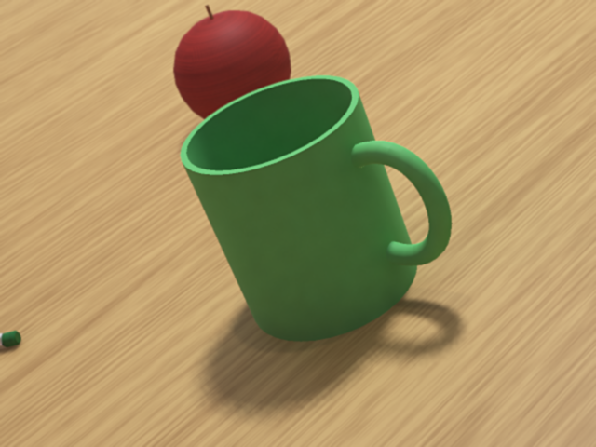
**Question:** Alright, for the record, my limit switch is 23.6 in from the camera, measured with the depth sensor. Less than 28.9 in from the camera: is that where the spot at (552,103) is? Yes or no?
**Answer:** Yes.

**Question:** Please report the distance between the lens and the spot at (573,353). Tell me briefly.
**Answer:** Looks like 16.2 in.

